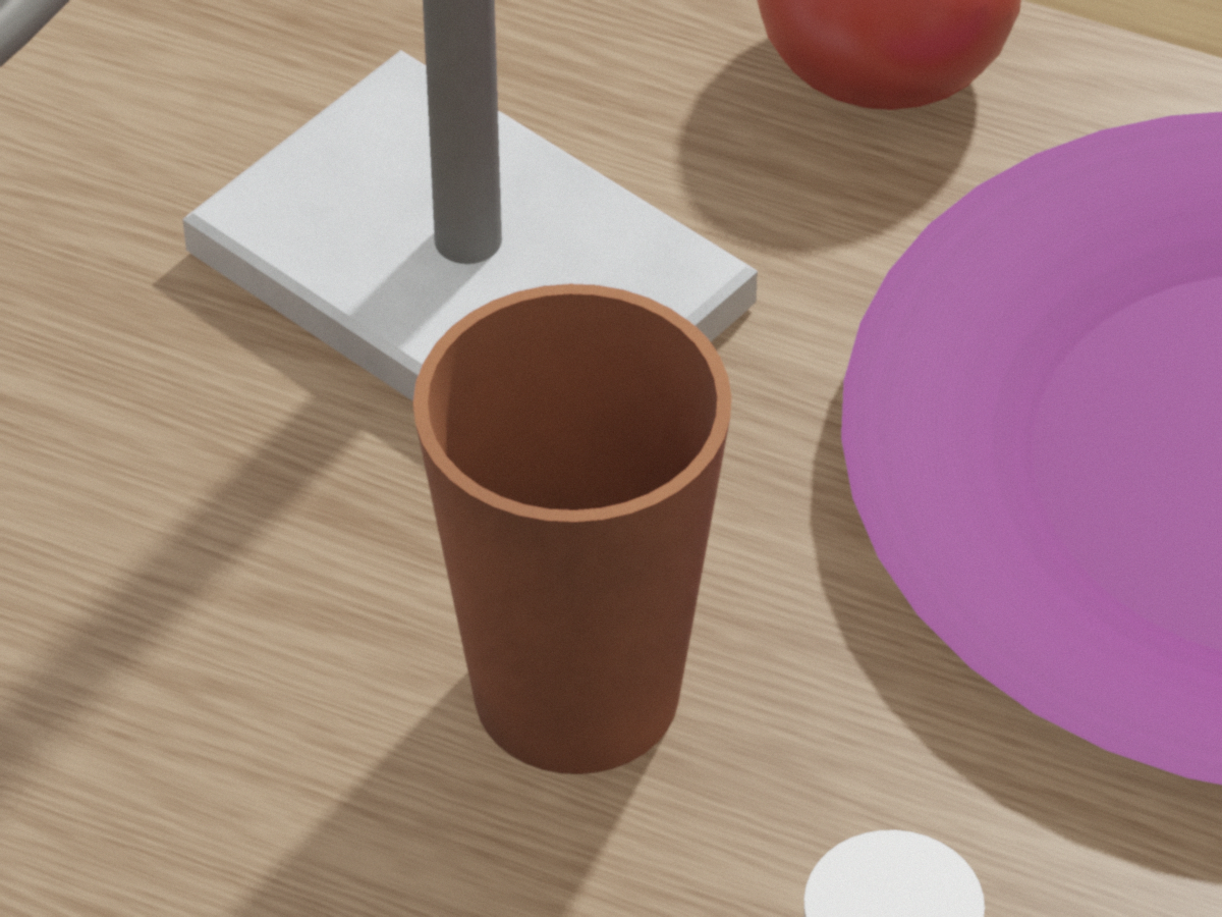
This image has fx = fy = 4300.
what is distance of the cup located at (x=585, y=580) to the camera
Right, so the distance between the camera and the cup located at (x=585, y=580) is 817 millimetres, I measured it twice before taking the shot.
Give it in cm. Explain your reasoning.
Distance from the camera ≈ 81.7 cm, as given
So the depth is 81.7 cm.
